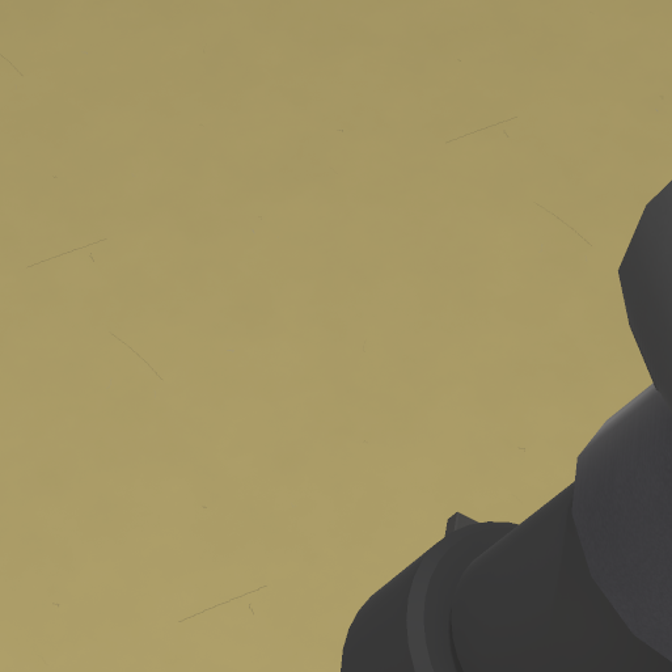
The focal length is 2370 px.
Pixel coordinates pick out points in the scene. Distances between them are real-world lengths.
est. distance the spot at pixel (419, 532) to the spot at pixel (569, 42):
0.583 meters
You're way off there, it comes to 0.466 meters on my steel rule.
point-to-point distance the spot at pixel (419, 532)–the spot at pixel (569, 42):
0.466 meters
